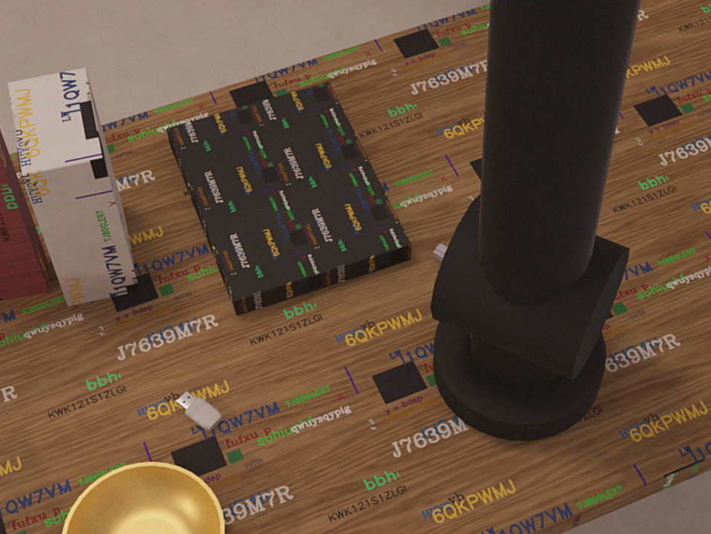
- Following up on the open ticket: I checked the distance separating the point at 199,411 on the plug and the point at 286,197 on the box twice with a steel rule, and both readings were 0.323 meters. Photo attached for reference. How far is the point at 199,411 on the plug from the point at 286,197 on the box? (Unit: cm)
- 32.3 cm
